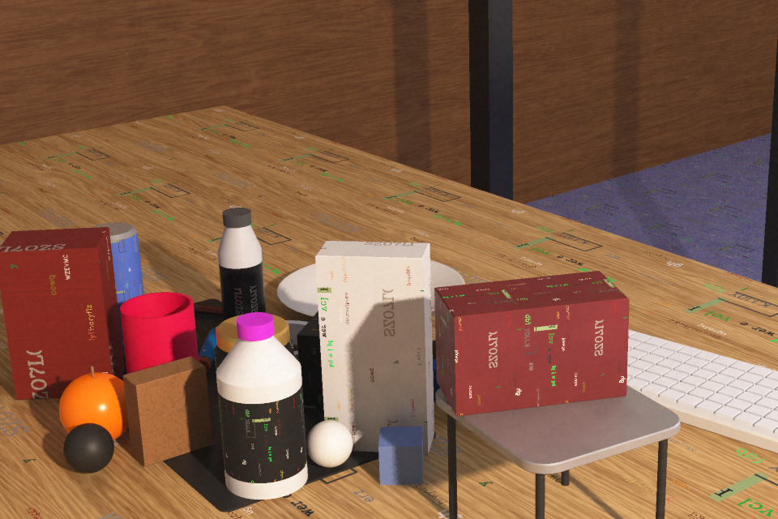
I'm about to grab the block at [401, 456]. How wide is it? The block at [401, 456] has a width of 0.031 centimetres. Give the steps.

0.031 centimetres can't be right, so I'll go by the picture.
Depth ≈ 106.4 cm
Opposite edges: (379, 455), (422, 455)
Apparent size = 422 − 379 = 43 px
Focal length ≈ 1290 px
Physical size = depth × apparent size ÷ focal length = 106.4 × 43 ÷ 1290 = 3.5 cm
